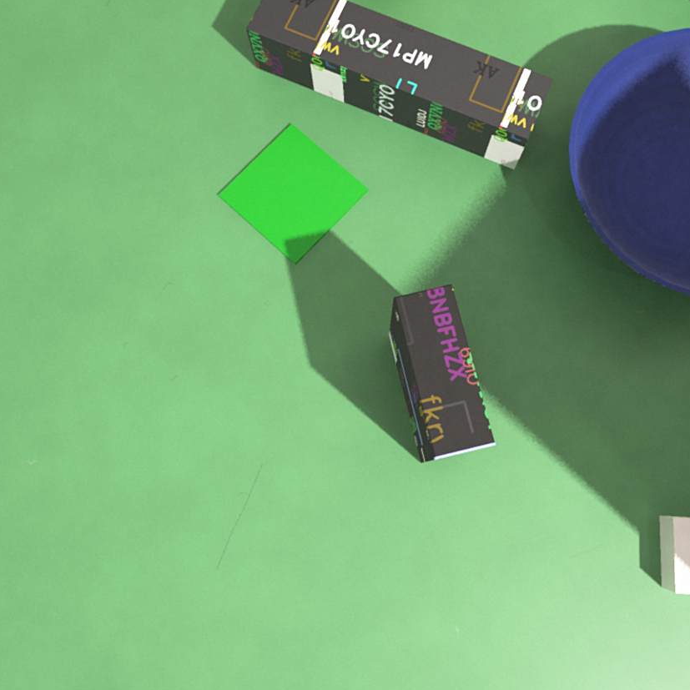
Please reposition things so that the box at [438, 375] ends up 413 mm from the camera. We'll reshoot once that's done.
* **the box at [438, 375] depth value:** 299 mm.
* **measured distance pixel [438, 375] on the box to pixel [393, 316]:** 47 mm.
